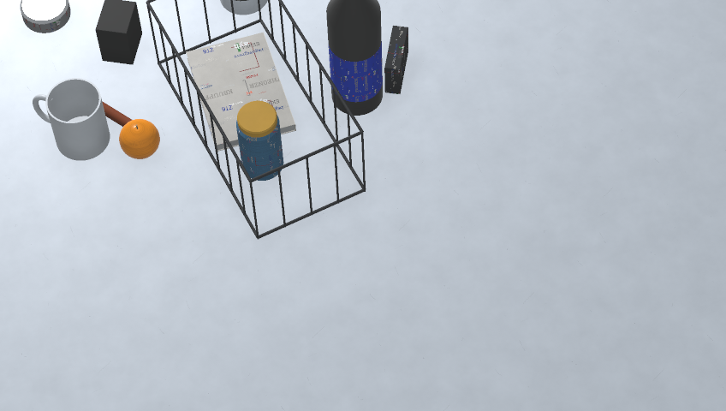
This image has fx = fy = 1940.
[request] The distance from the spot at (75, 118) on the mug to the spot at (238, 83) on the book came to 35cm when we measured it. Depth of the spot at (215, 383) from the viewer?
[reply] roughly 376cm
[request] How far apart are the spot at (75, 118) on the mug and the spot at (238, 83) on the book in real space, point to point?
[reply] 35cm
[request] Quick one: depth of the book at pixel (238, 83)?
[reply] roughly 410cm
